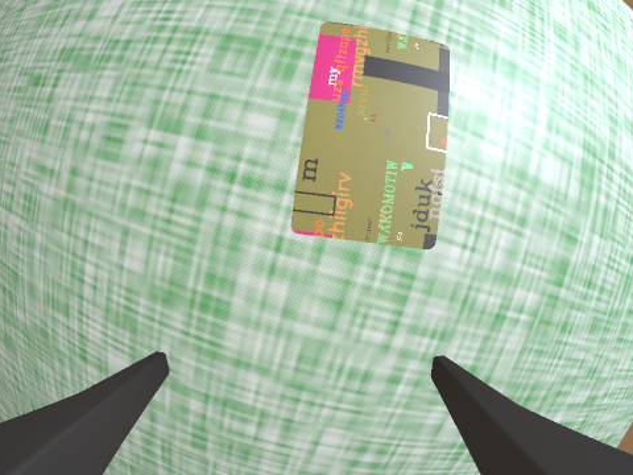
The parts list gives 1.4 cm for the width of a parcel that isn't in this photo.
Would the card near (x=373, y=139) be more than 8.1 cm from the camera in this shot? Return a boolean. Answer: true
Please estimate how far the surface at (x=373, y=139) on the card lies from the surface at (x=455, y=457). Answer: 16.2 cm
